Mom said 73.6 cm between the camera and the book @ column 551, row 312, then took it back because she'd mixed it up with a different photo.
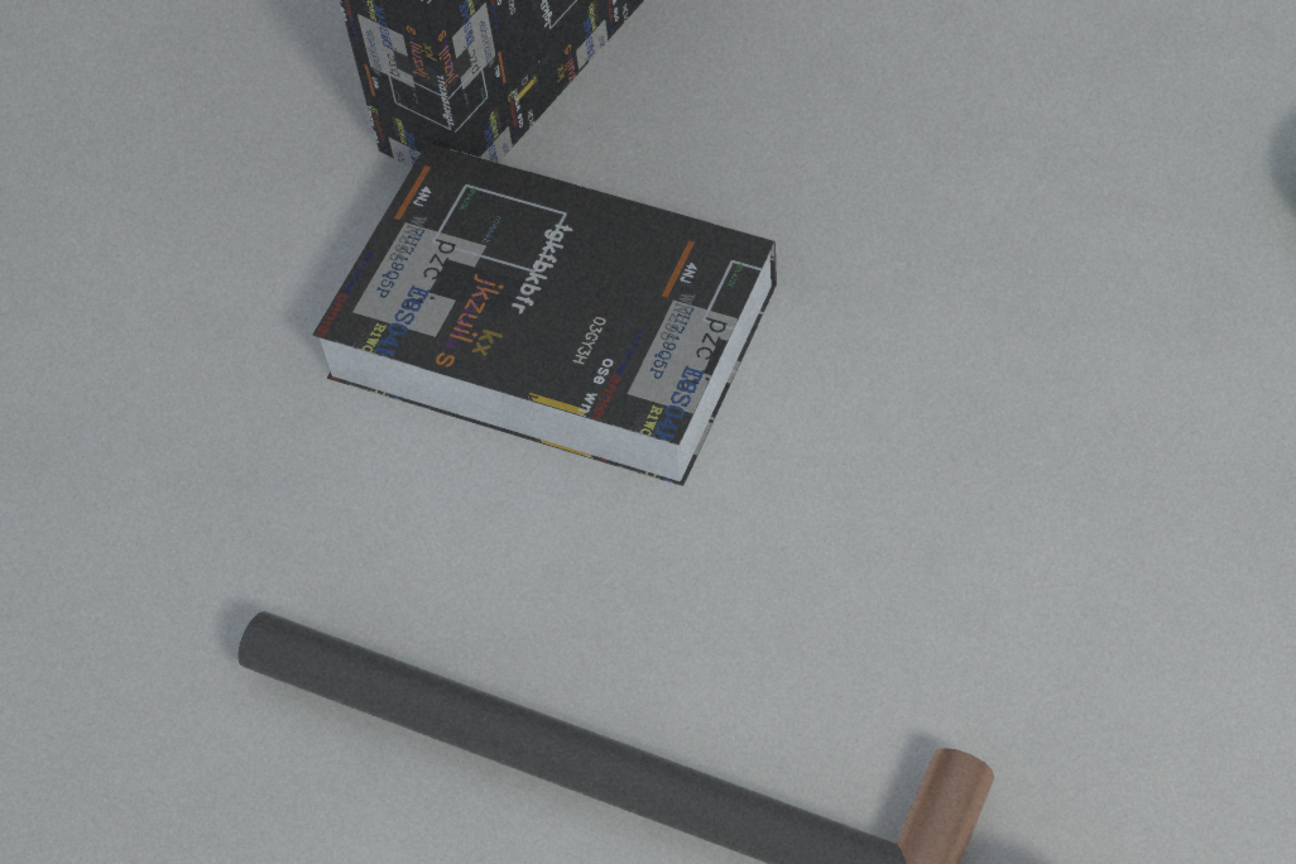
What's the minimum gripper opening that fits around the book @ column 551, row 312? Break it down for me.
Distance ≈ 100.2 cm
Edges: (507, 432), (581, 186)
Size in the image = sqrt((581 - 507)^2 + (432 - 186)^2) = 257 px
Focal length ≈ 2200 px
Physical size = distance * size in the image / focal length = 100.2 * 257 / 2200 = 11.7 cm
